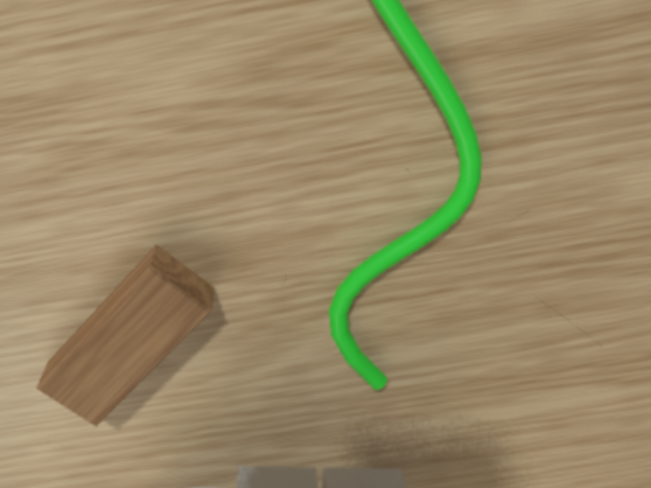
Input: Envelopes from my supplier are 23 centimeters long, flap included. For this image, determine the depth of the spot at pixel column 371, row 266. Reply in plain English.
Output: The z-distance from the camera to the spot at pixel column 371, row 266 is 20 centimeters.
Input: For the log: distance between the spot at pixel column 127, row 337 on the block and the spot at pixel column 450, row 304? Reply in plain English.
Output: Measured in 3D, the distance from the spot at pixel column 127, row 337 on the block to the spot at pixel column 450, row 304 is 9 centimeters.
